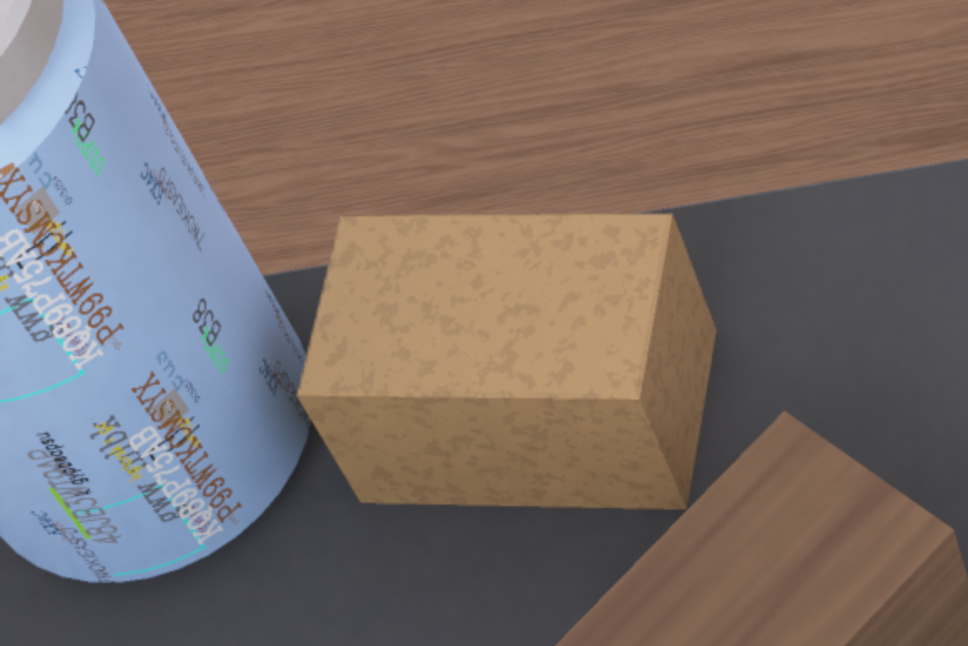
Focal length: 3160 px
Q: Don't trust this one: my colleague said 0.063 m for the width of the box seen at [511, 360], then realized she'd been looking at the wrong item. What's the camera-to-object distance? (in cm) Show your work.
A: Physical size ≈ 8.2 cm
Edges: (309, 354), (711, 362)
Size in the image = sqrt((711 - 309)^2 + (362 - 354)^2) = 402 px
Depth = focal length * physical size / size in the image = 3160 * 8.2 / 402 = 64.5 cm
